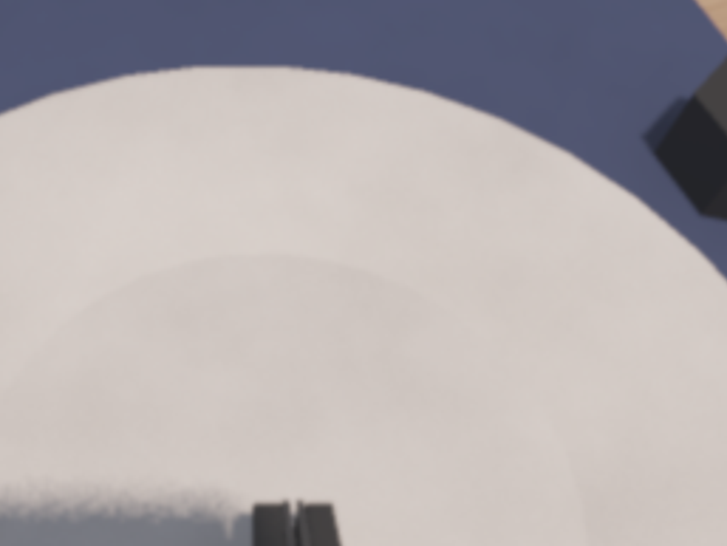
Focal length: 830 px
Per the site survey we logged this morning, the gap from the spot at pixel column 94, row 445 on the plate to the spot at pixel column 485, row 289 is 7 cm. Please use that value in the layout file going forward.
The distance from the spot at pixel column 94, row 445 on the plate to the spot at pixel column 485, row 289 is 7 cm.
